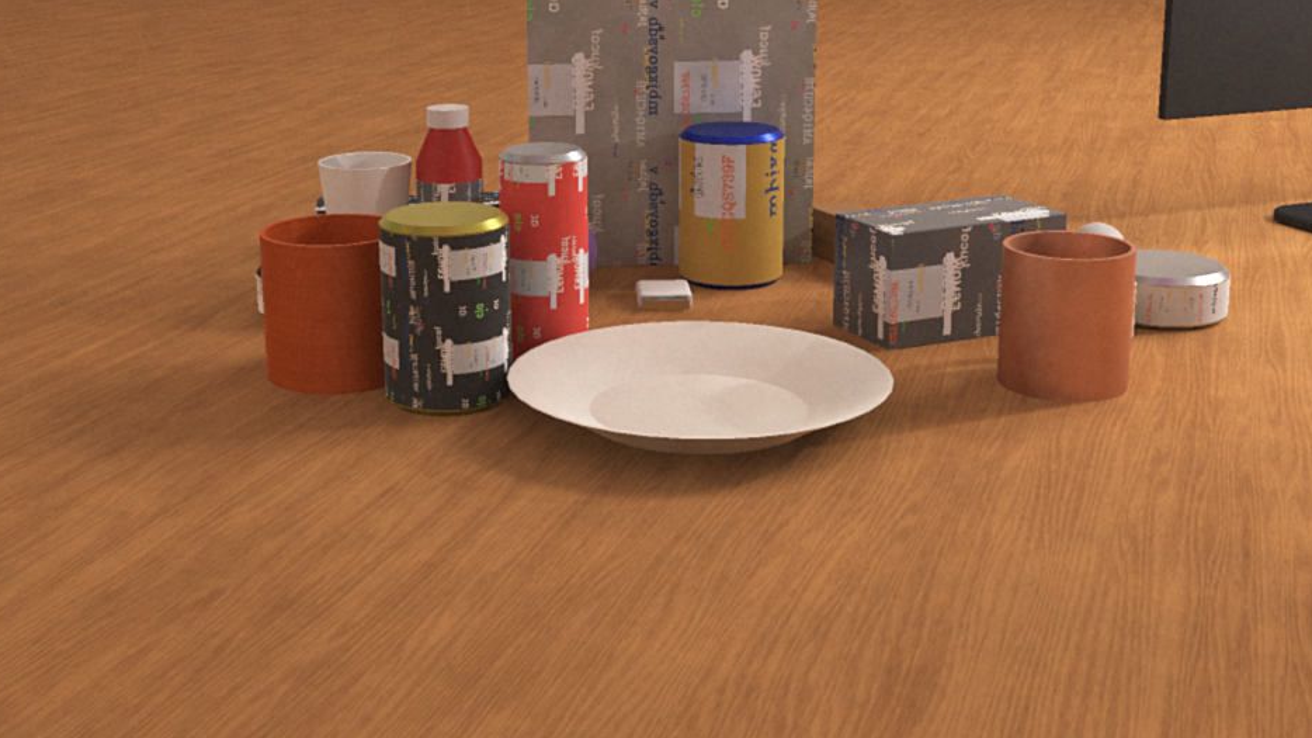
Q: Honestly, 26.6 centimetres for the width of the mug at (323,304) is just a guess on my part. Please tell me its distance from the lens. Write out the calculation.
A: Real size ≈ 7.1 cm
Edge pixels: (264, 304), (382, 303)
Size in the image = sqrt((382 - 264)^2 + (304 - 303)^2) = 118 px
Focal length ≈ 1750 px
Depth = focal length * real size / size in the image = 1750 * 7.1 / 118 = 105.3 cm
